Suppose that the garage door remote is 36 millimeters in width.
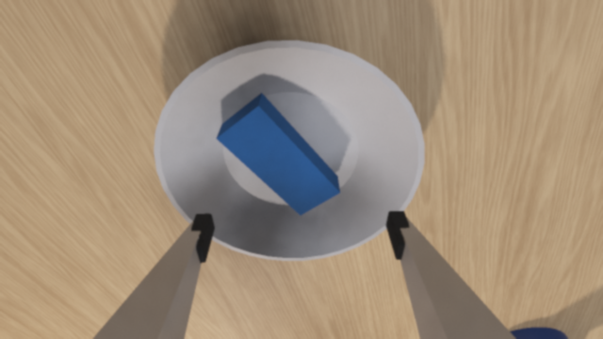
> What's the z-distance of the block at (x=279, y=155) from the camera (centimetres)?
17.5
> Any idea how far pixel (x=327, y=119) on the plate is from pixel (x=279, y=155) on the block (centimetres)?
3.4
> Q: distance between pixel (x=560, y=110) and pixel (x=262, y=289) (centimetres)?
24.5
